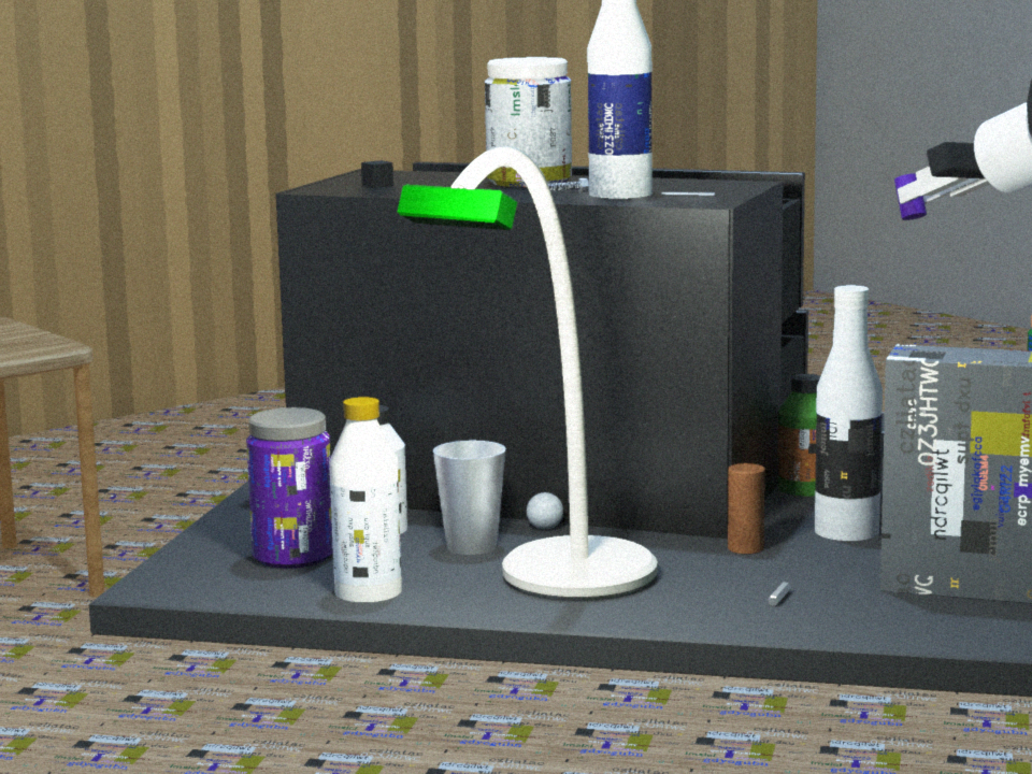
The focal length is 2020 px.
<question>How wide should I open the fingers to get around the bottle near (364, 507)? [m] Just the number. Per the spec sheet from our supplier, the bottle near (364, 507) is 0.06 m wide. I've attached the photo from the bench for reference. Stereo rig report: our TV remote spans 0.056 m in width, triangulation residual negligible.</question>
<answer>0.06</answer>
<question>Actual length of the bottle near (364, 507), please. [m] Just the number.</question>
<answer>0.19</answer>
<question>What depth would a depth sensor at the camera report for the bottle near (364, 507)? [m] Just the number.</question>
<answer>1.81</answer>
